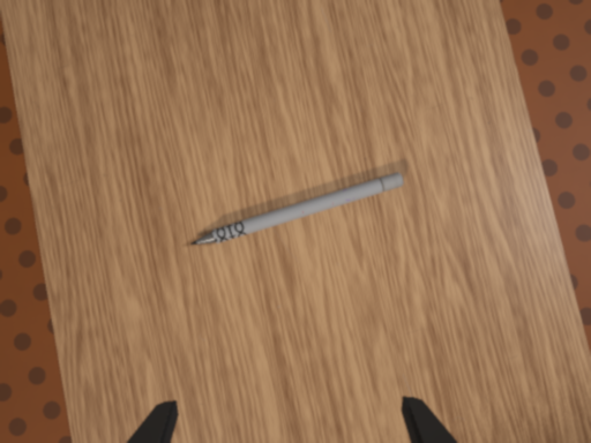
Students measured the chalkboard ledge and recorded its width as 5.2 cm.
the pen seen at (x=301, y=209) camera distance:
25 cm
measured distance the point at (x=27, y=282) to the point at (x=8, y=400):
7 cm
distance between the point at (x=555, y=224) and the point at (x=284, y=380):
18 cm
